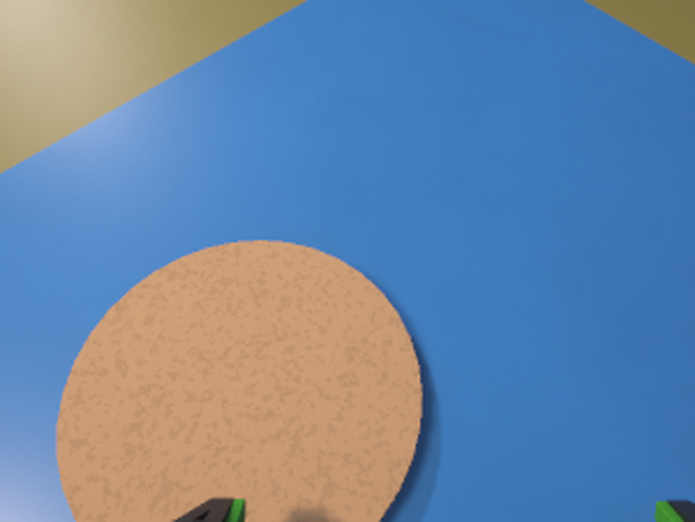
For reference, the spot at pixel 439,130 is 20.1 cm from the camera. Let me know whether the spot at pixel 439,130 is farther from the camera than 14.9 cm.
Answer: yes
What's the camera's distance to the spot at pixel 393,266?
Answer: 17.5 cm
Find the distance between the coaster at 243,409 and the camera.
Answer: 15.2 cm
